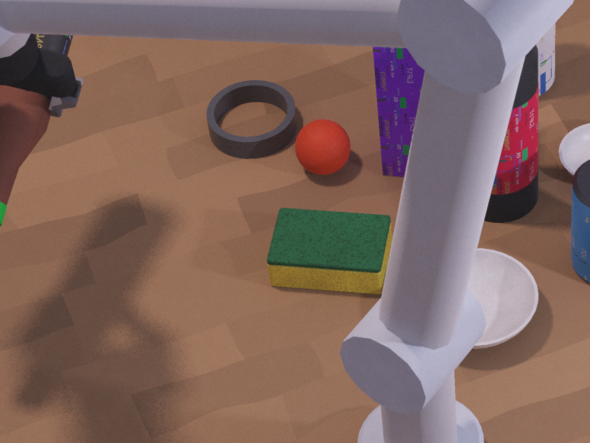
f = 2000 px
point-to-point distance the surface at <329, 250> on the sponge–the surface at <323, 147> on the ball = 13cm
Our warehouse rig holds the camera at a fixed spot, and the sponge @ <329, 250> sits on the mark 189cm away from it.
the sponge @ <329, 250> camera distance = 189cm
